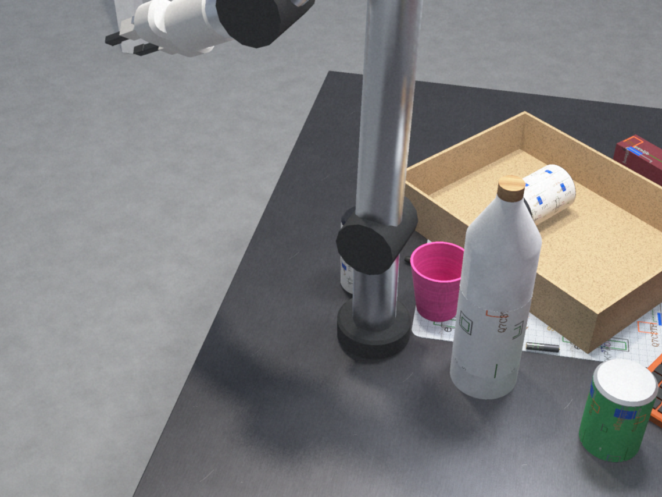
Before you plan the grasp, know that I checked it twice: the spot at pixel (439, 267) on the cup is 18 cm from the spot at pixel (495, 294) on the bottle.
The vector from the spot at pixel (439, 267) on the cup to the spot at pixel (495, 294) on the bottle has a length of 18 cm.
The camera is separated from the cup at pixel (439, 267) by 98 cm.
